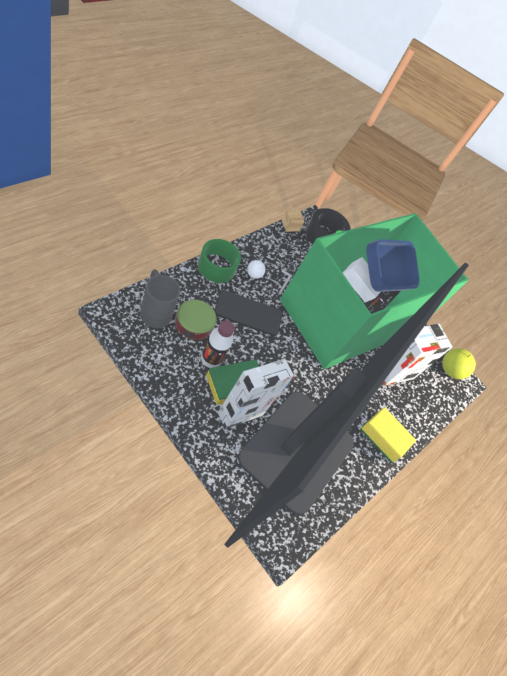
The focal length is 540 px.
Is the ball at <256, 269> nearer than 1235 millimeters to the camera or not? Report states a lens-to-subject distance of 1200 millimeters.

Yes.

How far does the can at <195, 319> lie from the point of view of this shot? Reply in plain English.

The distance from the camera to the can at <195, 319> is 1083 millimeters.

